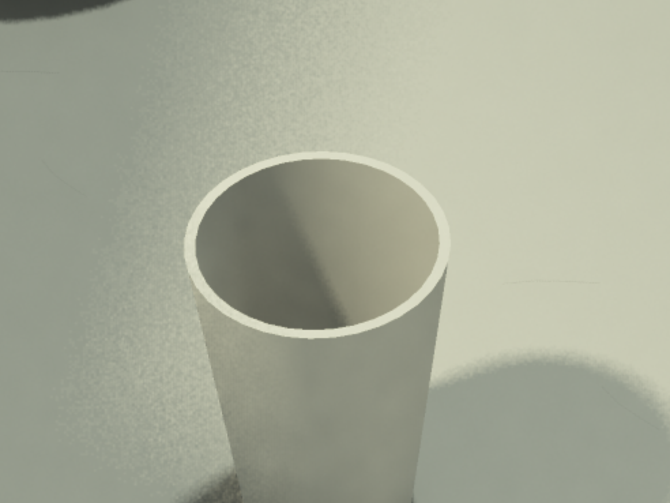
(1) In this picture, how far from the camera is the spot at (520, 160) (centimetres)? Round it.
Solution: Somewhere near 90 centimeters.
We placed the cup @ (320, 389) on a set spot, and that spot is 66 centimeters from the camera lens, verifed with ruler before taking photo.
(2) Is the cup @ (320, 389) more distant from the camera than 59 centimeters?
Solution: yep
